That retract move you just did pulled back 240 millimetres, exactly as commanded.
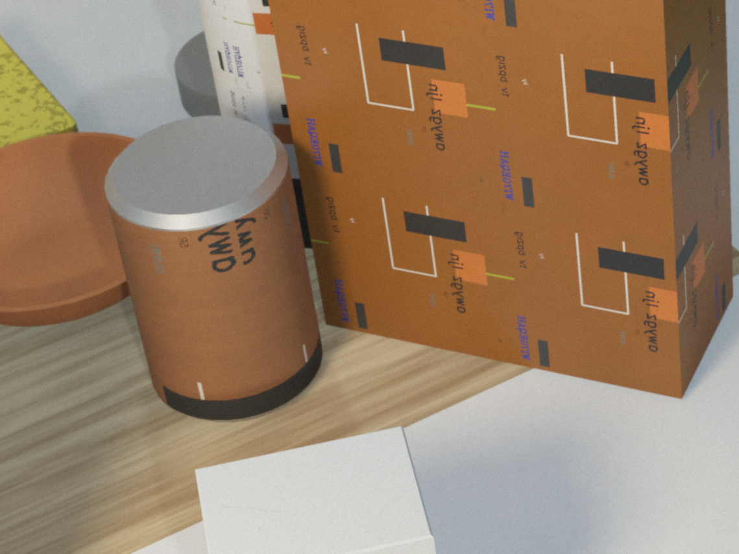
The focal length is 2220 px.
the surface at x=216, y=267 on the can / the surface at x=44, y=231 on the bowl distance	194 millimetres
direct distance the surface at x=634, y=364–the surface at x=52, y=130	324 millimetres
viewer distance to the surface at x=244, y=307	885 millimetres
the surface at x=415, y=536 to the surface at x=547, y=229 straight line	181 millimetres
